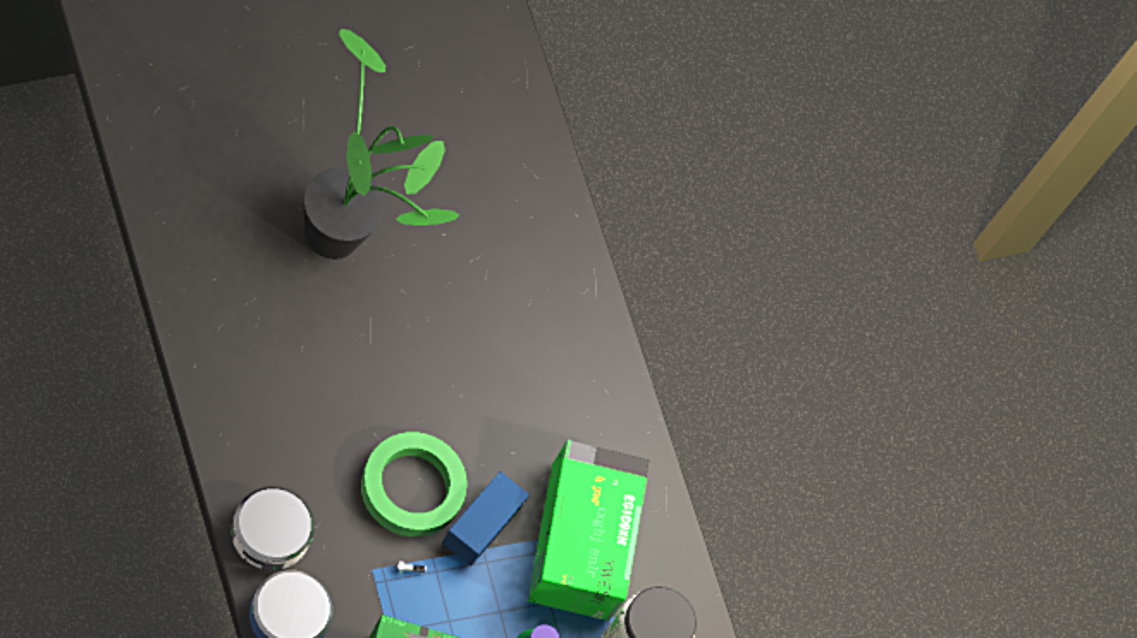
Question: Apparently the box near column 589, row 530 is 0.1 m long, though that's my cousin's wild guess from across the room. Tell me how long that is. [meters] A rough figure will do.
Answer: 0.2 m.

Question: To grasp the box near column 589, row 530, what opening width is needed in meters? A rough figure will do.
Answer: 0.1 m.

